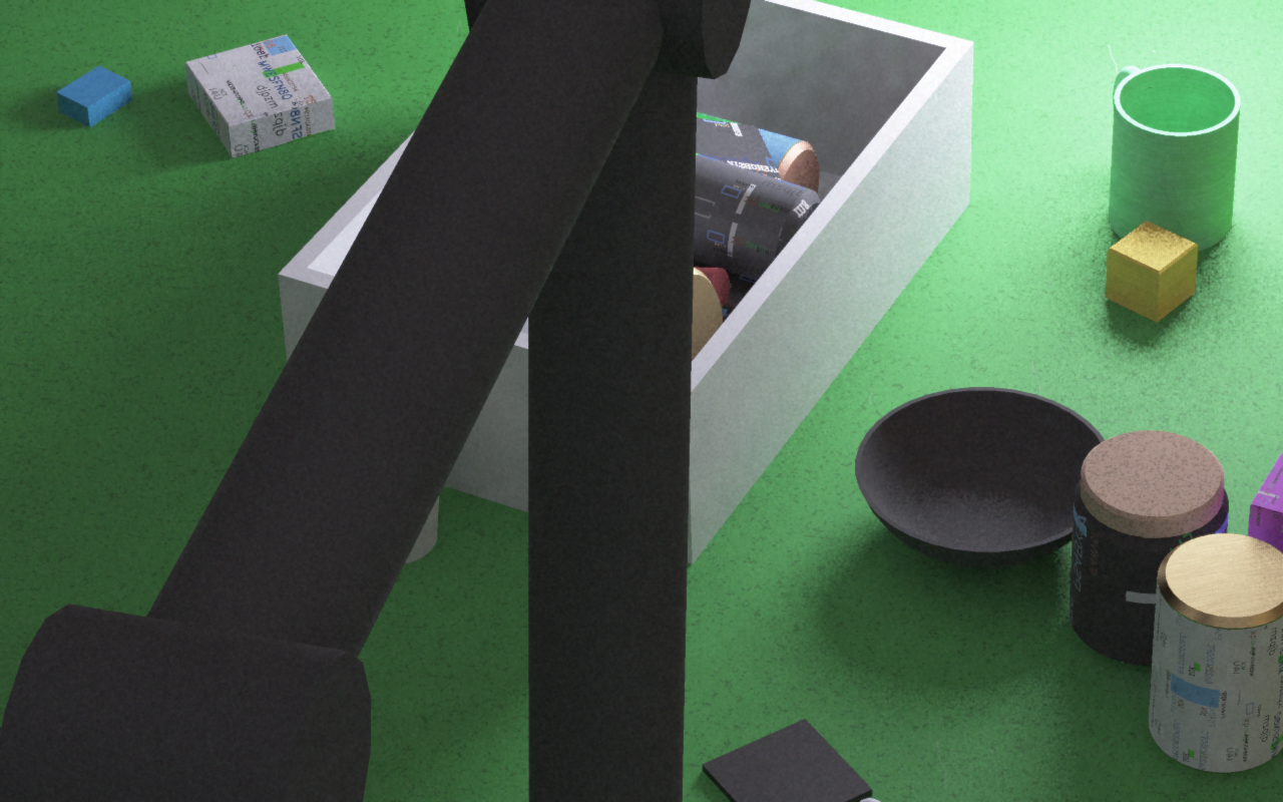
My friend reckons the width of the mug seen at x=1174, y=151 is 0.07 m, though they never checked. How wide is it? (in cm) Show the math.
Distance from the camera ≈ 260.3 cm
Edge pixels: (1111, 151), (1236, 160)
Apparent span = √((1236 - 1111)² + (160 - 151)²) = 125 px
Focal length ≈ 4300 px
Actual span = distance from the camera · apparent span / focal length = 260.3 · 125 / 4300 = 7.6 cm
